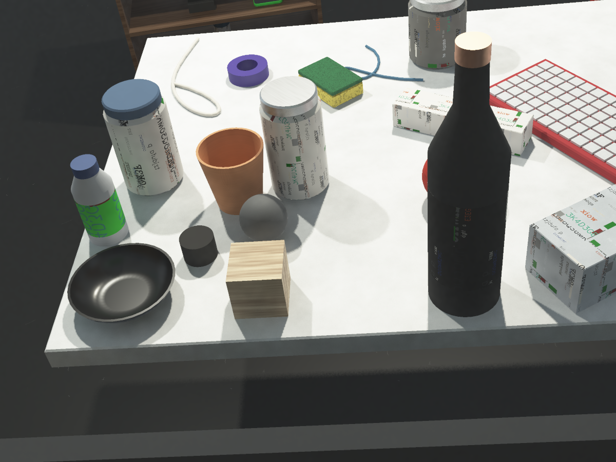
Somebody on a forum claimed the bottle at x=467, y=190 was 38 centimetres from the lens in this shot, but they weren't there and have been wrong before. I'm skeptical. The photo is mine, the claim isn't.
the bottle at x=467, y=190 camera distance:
73.2 centimetres
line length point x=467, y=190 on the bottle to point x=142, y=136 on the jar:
43.1 centimetres
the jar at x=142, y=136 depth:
98.2 centimetres
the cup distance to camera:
95.4 centimetres
